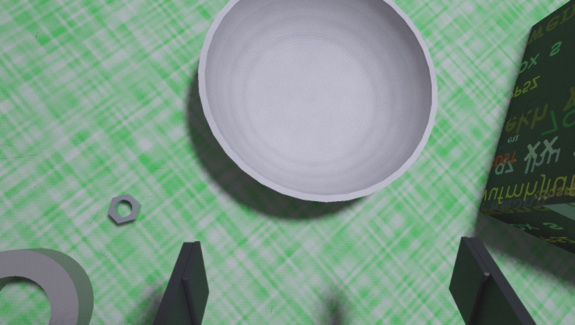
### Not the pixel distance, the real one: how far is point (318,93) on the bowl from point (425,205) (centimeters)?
8.8

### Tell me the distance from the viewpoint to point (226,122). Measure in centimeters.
18.7

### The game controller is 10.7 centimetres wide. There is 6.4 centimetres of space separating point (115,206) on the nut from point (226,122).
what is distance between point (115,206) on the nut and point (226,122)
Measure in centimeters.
6.4

